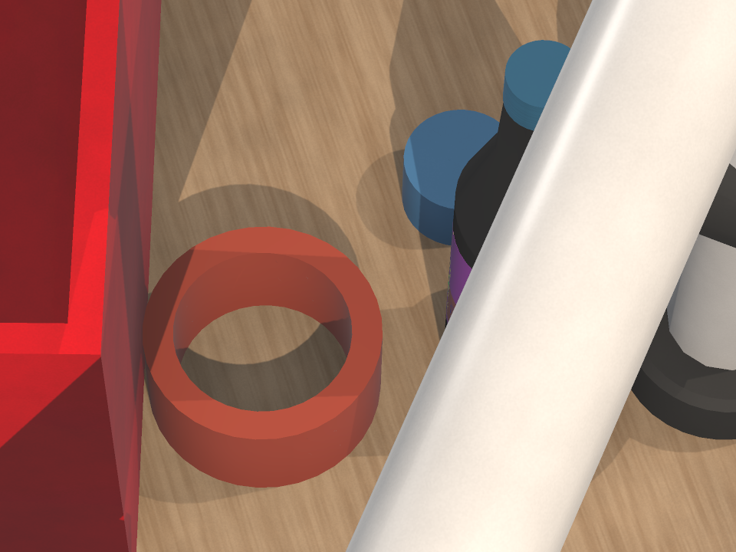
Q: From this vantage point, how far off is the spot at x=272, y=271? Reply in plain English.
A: Somewhere near 130 centimeters.
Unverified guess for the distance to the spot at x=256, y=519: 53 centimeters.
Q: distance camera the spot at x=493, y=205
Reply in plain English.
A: The depth is 117 centimeters.
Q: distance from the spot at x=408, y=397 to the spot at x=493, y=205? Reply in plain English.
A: ~16.2 centimeters
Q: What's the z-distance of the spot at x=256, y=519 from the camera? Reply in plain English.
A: Around 127.9 centimeters.
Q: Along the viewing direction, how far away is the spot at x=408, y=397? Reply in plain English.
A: The camera is 130.7 centimeters from the spot at x=408, y=397.
